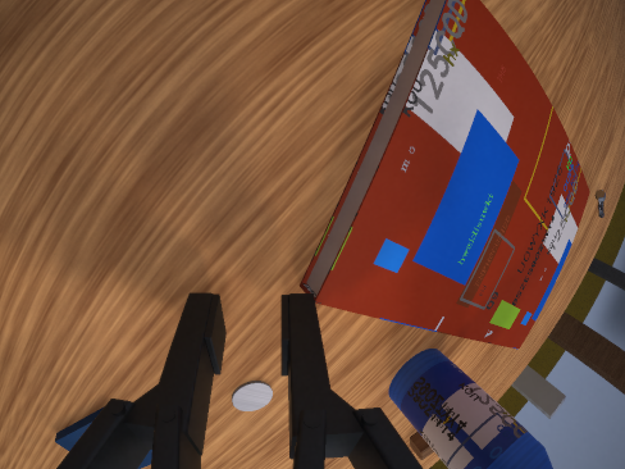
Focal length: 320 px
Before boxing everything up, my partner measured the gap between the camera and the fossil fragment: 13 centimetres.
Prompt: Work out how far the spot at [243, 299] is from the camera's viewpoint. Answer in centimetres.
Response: 12.5 centimetres

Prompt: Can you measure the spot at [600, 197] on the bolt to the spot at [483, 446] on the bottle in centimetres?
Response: 31.4 centimetres

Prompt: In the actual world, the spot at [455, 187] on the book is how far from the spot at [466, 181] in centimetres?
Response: 0.9 centimetres

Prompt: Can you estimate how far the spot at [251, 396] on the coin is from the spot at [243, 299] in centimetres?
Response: 5.7 centimetres

